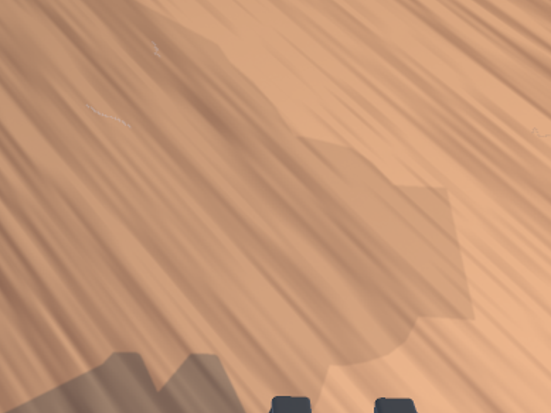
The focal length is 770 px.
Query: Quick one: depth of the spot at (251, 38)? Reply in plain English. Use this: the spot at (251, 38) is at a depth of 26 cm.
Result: According to the information above, 26 cm.
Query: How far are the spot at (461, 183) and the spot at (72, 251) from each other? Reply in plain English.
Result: I get 12 cm.
